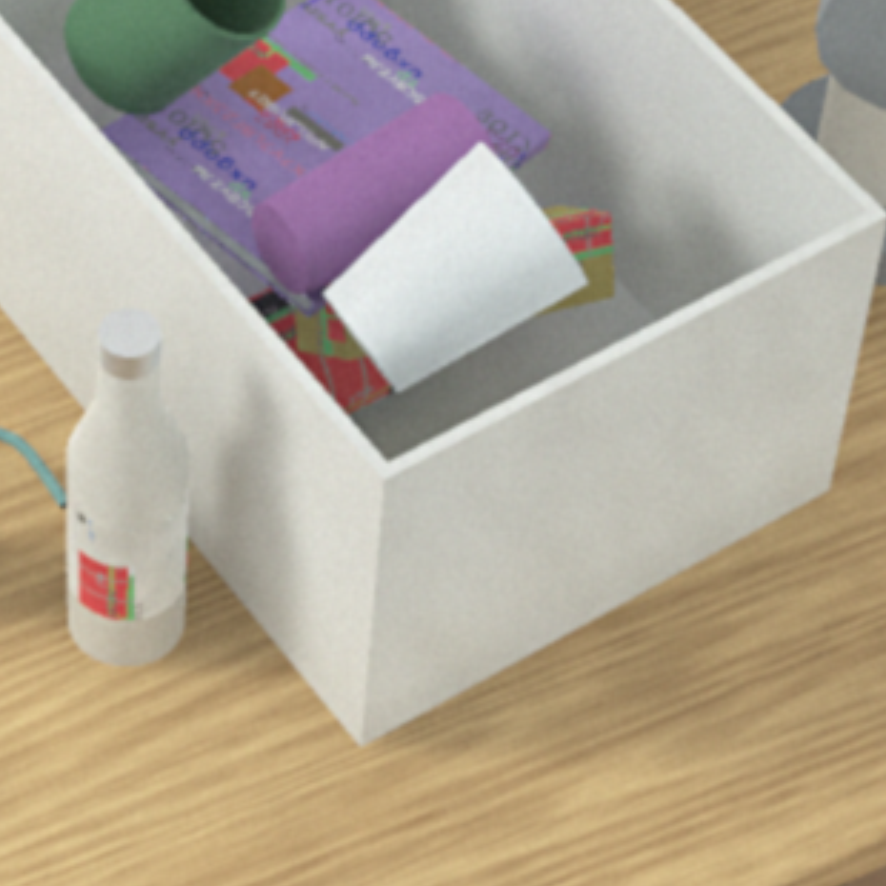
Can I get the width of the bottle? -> roughly 0.06 m
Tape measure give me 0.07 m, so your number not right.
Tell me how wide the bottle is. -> 0.07 m
